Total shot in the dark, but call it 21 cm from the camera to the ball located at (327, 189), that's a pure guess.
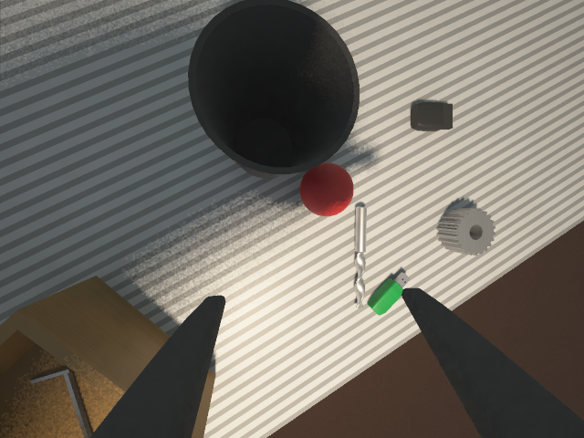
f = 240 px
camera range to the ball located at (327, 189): 16.9 cm
